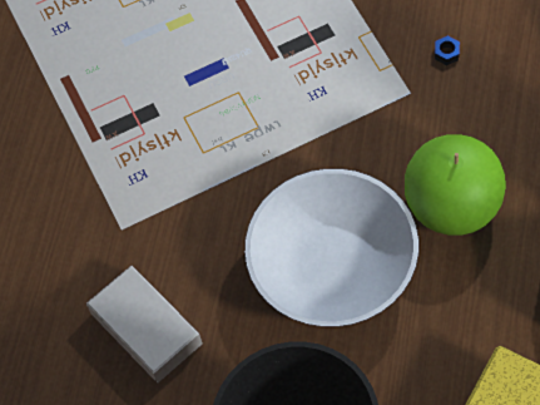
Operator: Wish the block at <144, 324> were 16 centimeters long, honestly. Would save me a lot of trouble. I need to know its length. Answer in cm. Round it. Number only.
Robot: 7
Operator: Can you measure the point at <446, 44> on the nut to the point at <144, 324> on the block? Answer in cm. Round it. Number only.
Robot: 28
